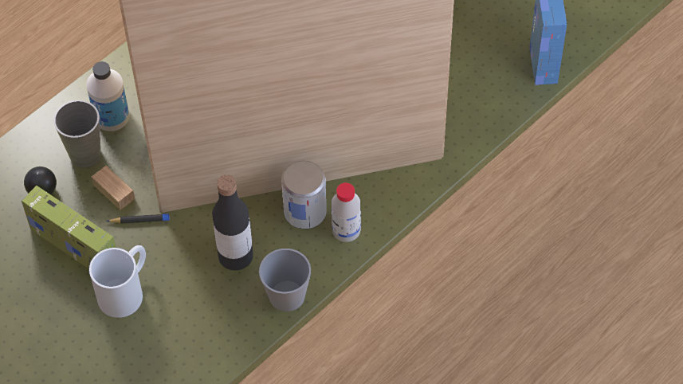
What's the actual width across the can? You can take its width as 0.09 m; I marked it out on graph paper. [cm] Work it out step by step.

Real size = 9.0 cm (as stated)
So the width is 9.0 cm.
